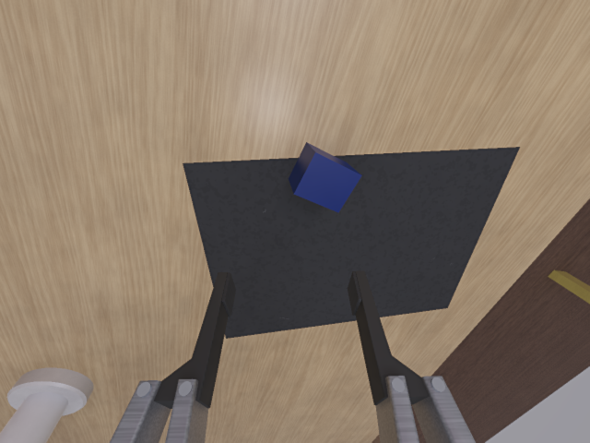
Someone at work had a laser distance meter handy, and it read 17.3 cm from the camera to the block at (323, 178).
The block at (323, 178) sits 17.3 cm from the camera.
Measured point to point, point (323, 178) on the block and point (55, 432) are 52.3 cm apart.
